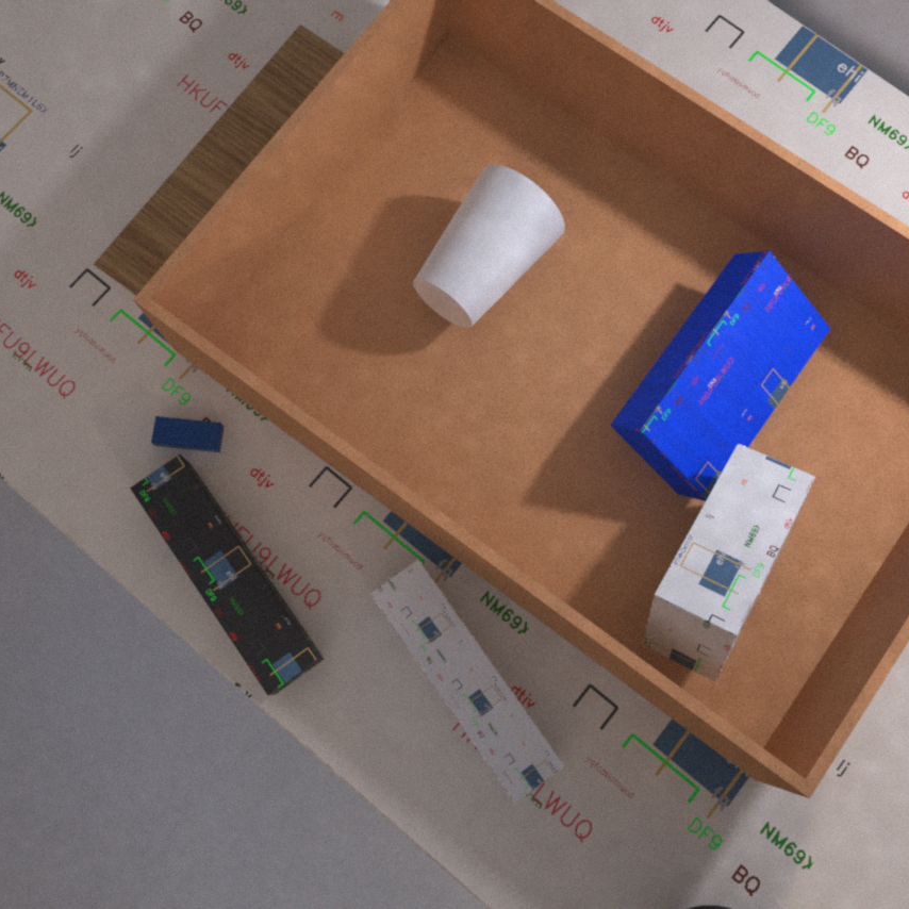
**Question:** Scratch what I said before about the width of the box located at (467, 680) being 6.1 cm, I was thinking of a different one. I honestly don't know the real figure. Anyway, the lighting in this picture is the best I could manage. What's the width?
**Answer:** 4.6 cm.

